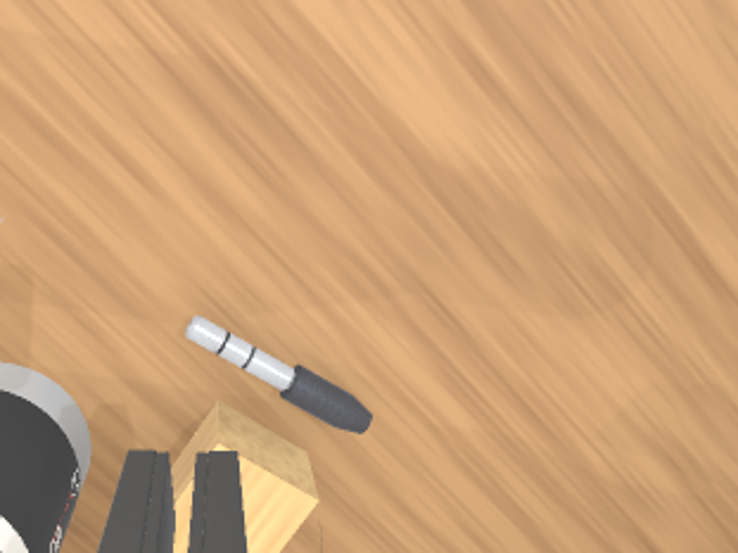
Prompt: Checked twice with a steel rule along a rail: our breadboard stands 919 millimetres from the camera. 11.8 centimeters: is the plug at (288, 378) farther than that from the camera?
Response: Yes.

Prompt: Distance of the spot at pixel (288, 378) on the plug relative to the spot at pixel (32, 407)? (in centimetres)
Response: 6.2 centimeters.

